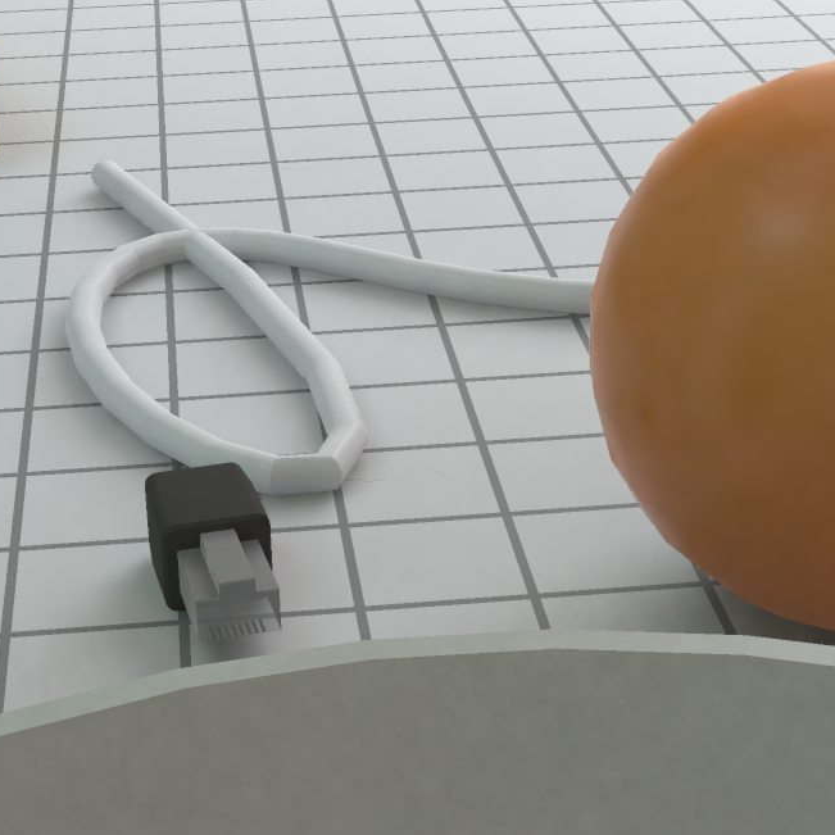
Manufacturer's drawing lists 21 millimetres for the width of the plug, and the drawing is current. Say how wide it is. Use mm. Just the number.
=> 21
